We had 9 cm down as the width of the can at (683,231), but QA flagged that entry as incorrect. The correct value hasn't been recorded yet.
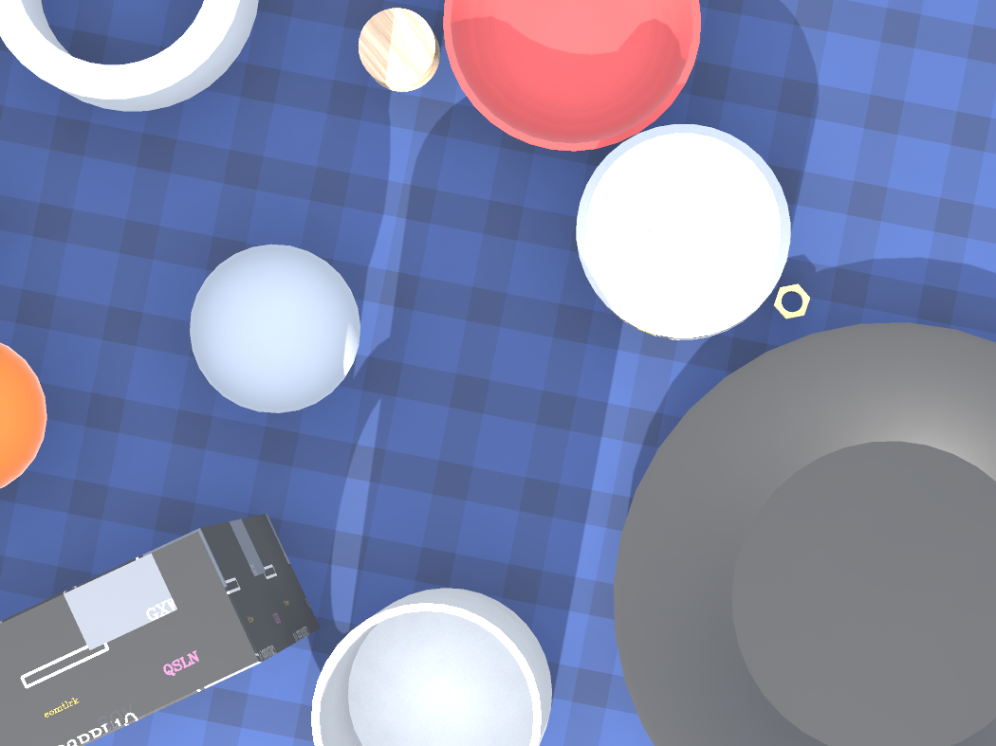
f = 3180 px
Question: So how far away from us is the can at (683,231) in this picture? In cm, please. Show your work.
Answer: Physical size ≈ 8.5 cm
Endpoints: (607, 307), (759, 156)
Size in the image = √((759 - 607)² + (307 - 156)²) = 214 px
Depth = focal length · physical size / size in the image = 3180 · 8.5 / 214 = 126.3 cm
